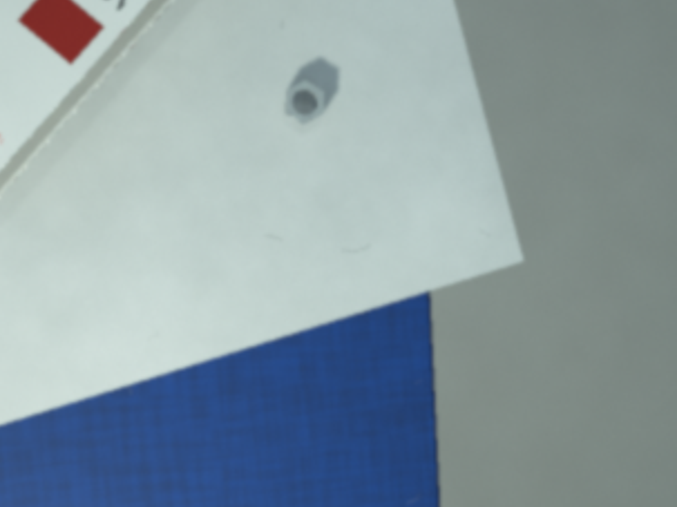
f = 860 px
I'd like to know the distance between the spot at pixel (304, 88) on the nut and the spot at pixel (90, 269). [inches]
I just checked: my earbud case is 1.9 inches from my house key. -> 4.7
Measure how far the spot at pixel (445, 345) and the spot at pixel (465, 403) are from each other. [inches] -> 3.8
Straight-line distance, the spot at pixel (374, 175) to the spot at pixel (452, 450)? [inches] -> 39.3
